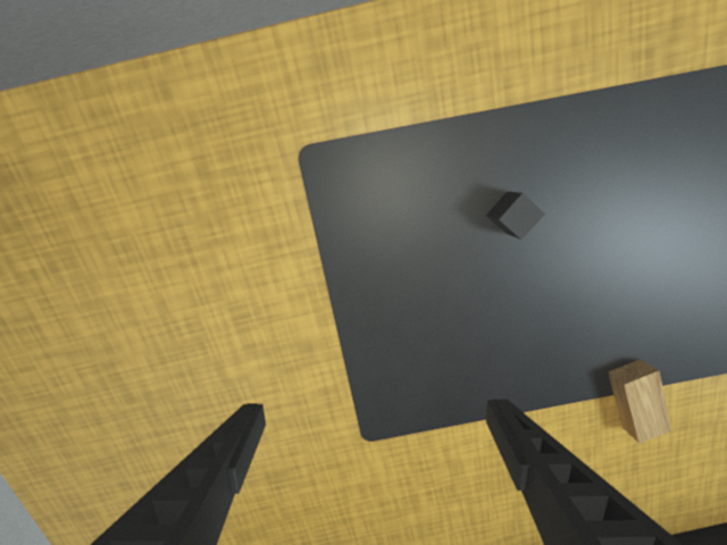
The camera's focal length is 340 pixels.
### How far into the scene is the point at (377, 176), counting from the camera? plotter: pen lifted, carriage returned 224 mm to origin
302 mm

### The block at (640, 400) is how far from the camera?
362 mm

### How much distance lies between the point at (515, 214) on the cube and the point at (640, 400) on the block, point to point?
262 mm

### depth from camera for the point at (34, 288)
314 mm

